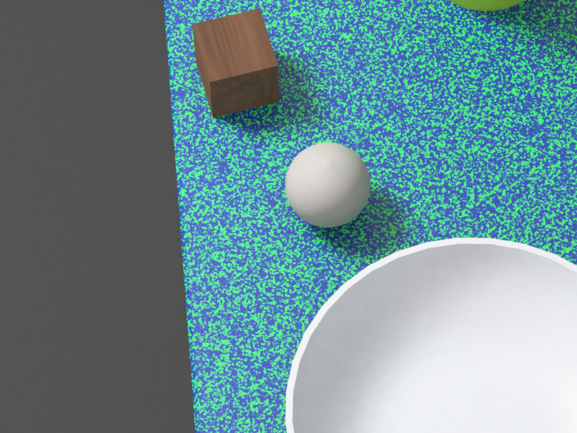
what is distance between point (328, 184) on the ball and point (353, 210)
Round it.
2cm
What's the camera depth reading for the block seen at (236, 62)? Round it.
103cm
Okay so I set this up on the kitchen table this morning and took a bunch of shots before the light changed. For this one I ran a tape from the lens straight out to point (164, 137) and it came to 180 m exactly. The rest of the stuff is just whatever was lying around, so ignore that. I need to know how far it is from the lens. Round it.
About 181cm, going by the photo. Is 180 m a typo?
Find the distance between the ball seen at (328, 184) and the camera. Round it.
99cm
